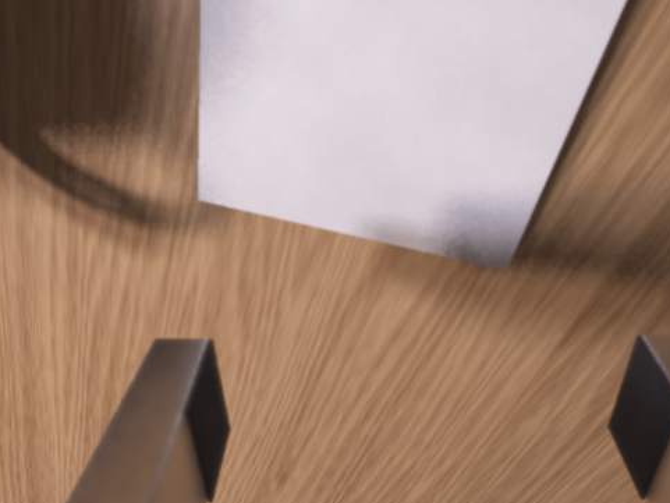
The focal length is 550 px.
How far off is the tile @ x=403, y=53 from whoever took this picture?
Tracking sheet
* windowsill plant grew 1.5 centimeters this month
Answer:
10.9 centimeters.
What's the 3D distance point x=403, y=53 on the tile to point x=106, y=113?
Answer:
7.6 centimeters.
